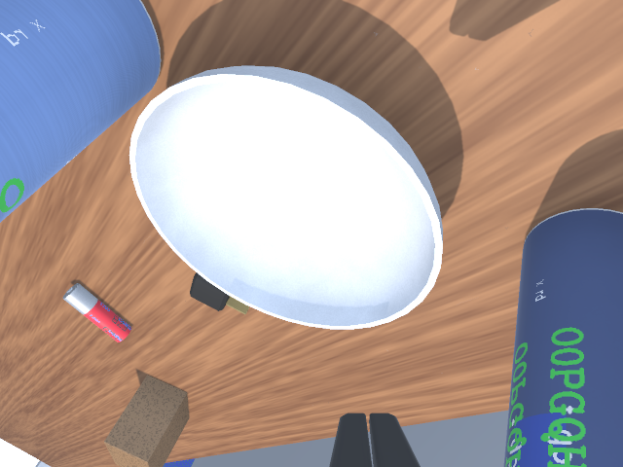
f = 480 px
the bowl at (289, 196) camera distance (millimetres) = 256
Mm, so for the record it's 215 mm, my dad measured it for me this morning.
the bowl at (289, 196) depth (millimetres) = 215
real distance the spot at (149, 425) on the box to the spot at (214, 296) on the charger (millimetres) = 216
